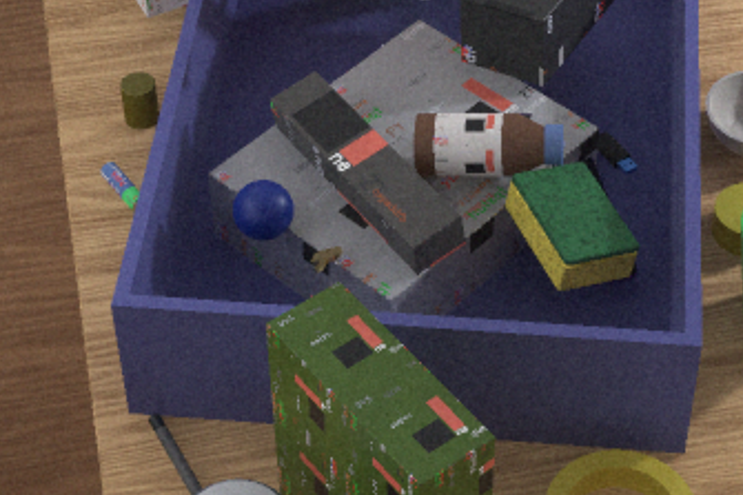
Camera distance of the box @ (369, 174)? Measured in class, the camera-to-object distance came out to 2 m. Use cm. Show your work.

Depth = 200.0 cm (as stated)
There's nothing to calculate: the depth is 200.0 cm.
